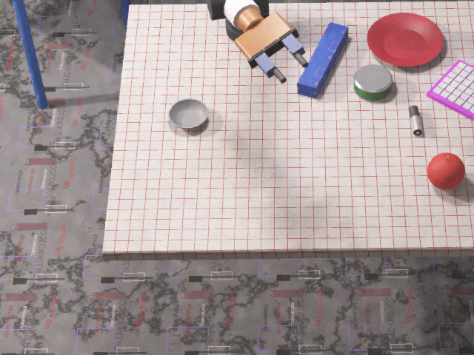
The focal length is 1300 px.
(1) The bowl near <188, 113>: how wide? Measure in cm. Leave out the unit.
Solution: 8
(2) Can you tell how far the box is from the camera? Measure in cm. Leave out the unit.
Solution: 289
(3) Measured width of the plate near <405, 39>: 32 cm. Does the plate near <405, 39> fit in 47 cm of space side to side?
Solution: Yes
